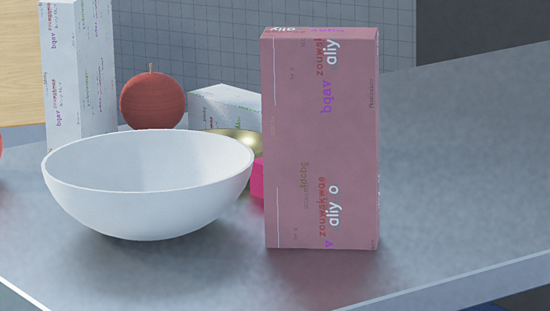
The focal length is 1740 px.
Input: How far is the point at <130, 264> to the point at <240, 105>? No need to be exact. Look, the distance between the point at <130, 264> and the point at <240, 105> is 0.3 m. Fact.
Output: 0.3 m
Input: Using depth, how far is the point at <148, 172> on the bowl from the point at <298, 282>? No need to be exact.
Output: 0.2 m
